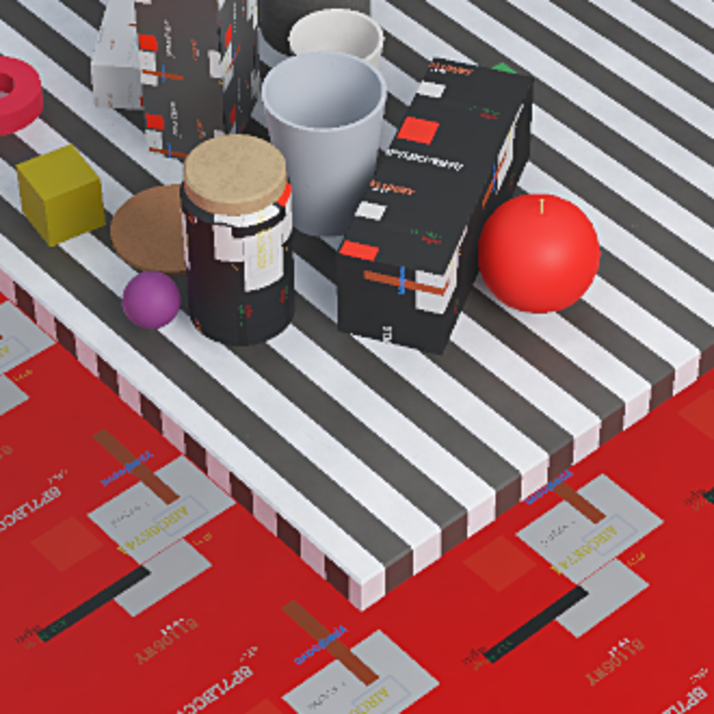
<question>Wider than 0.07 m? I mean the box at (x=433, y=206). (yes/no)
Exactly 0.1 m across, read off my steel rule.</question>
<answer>yes</answer>
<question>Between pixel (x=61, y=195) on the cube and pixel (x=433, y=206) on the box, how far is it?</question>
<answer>approx. 0.32 m</answer>
